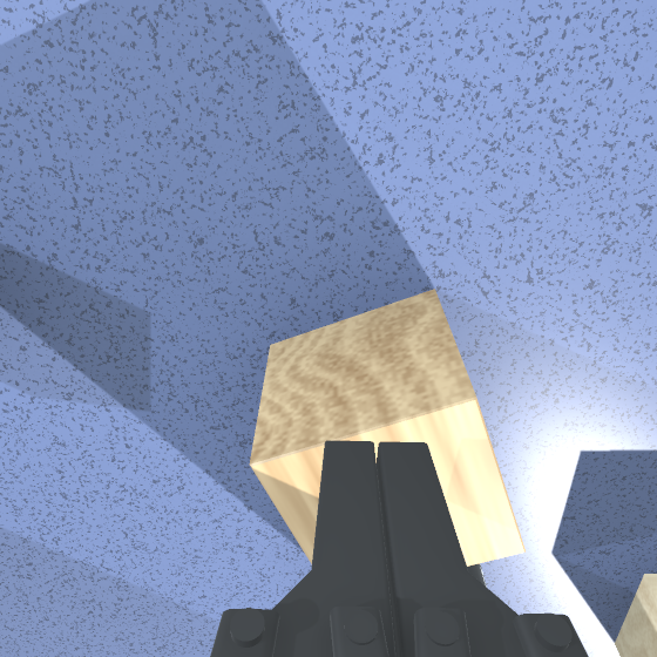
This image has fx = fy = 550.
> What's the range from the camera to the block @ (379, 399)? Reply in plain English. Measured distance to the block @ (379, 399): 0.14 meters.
The depth is 0.14 meters.
